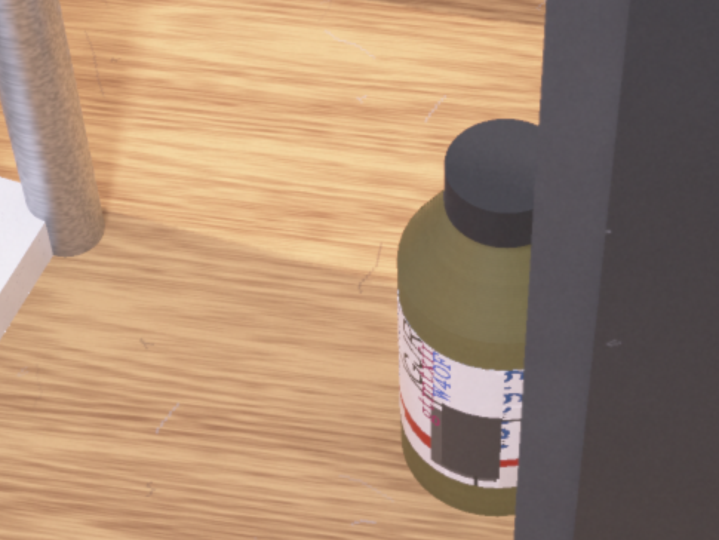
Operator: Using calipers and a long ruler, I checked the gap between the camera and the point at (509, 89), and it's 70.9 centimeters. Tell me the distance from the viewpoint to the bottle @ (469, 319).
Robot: 53.2 centimeters
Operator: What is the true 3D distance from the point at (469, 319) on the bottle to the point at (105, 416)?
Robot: 14.7 centimeters
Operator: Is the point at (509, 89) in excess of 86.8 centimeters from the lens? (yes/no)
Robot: no
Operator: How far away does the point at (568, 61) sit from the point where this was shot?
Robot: 24.2 centimeters
